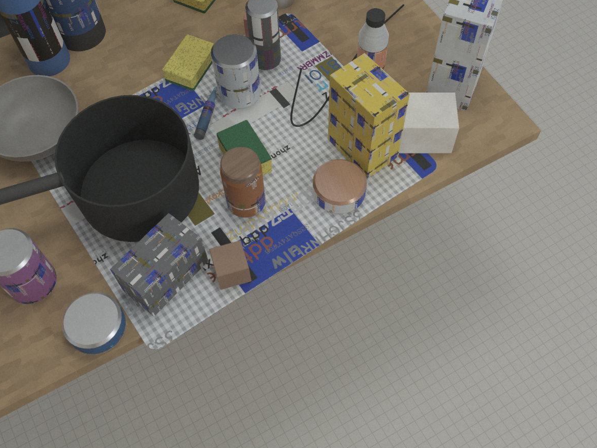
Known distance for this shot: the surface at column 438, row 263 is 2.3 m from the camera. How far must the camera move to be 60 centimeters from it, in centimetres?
Going by the figure you gave, it's 170 centimeters.
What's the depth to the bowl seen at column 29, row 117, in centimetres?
The camera depth at the bowl seen at column 29, row 117 is 160.3 centimeters.
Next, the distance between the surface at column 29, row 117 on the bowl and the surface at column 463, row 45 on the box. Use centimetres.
The 3D distance between the surface at column 29, row 117 on the bowl and the surface at column 463, row 45 on the box comes to 98.2 centimeters.
